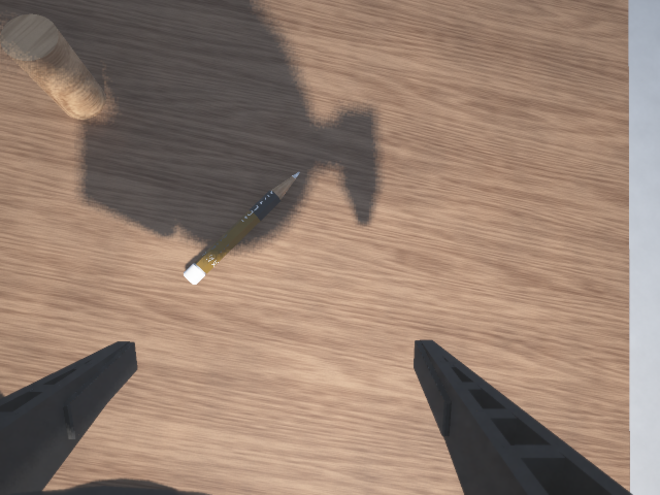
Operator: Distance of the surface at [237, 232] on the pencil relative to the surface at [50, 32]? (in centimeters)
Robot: 13.1
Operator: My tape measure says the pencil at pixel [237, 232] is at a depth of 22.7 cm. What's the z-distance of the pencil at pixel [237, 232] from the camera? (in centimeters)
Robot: 22.7
